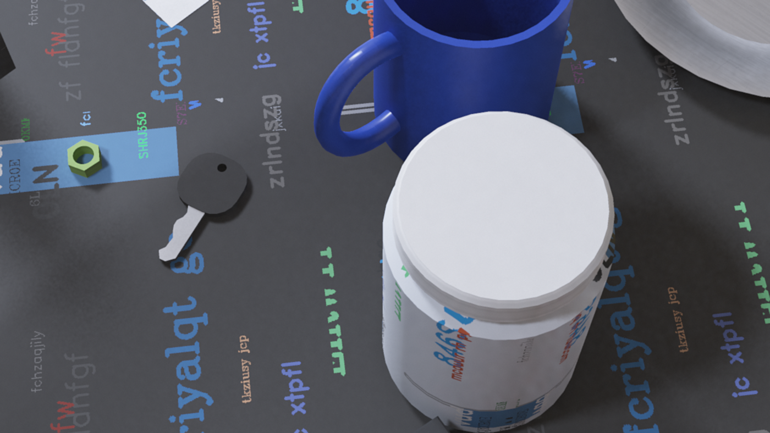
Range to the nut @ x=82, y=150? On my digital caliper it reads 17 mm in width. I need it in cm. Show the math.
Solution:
Actual span = 1.7 cm, as given
Opposite edges: (68, 159), (101, 157)
Span in the image = sqrt((101 - 68)^2 + (159 - 157)^2) = 33 px
Focal length ≈ 1370 px
Depth = focal length * actual span / span in the image = 1370 * 1.7 / 33 = 70.6 cm
